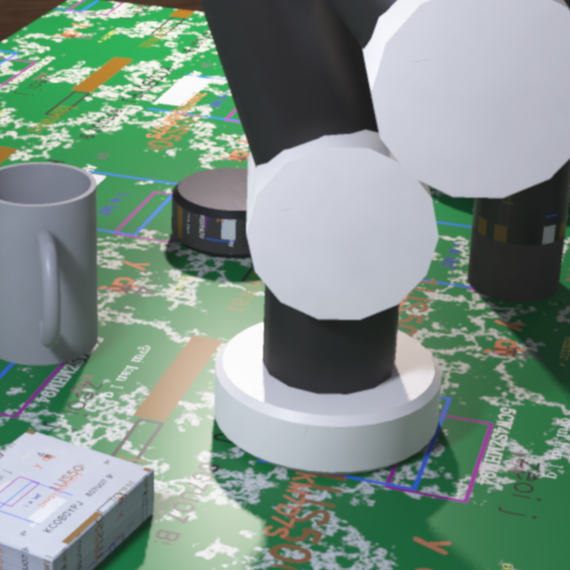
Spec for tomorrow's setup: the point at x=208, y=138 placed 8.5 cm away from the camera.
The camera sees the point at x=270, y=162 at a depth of 78 cm.
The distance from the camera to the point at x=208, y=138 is 126.5 cm.
